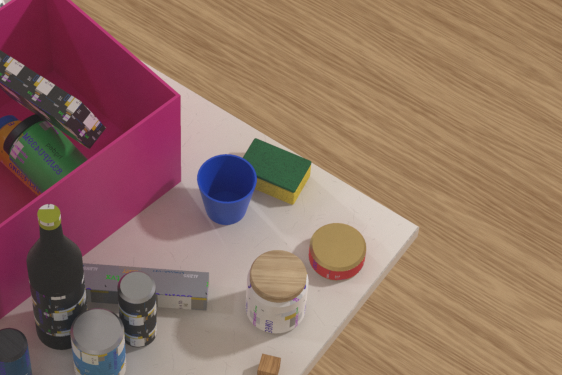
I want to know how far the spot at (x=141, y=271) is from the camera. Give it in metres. 2.45
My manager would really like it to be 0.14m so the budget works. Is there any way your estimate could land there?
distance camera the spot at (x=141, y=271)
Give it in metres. 2.45
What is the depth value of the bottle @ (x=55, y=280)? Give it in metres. 2.37
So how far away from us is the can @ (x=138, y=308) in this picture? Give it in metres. 2.43
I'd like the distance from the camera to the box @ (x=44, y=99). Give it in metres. 2.48
